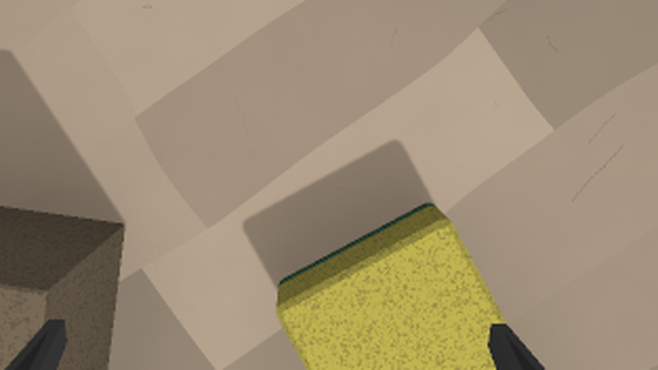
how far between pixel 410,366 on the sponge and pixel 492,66 Roughly 10.9 cm.
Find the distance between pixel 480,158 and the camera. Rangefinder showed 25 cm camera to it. 25 cm, going by the figure you gave.
